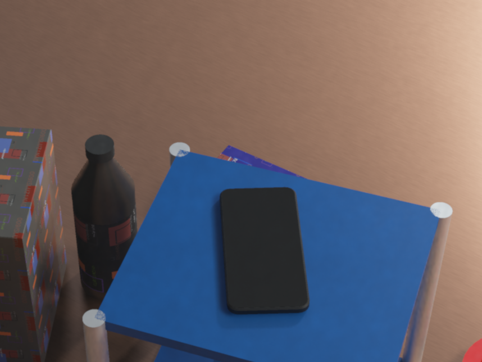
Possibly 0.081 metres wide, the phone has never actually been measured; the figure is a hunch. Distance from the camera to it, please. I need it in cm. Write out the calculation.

Physical size ≈ 7.2 cm
Endpoints: (223, 253), (302, 248)
Size in pixels = √((302 − 223)² + (253 − 248)²) = 79 px
Focal length ≈ 1270 px
Depth = focal length × physical size ÷ size in pixels = 1270 × 7.2 ÷ 79 = 115.7 cm
